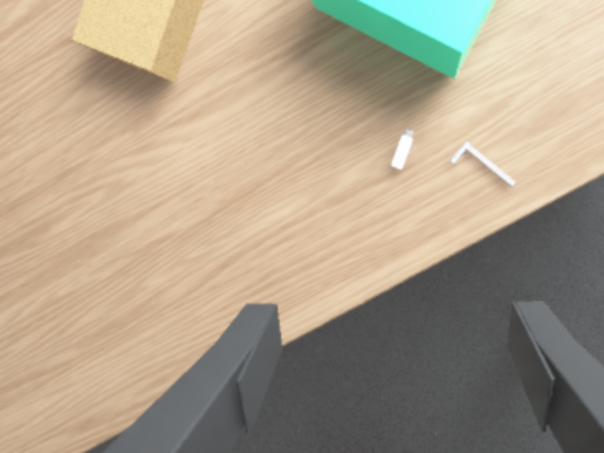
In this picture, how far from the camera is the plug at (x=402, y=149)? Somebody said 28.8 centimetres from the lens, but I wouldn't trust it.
36.5 centimetres.
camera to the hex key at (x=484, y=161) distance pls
34.6 centimetres.
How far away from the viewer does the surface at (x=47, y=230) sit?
49.2 centimetres.
